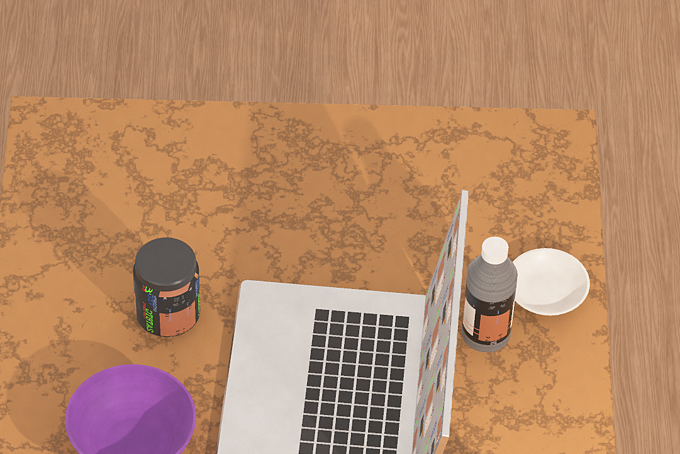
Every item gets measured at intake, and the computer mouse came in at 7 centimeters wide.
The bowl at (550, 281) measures 9 centimeters across.
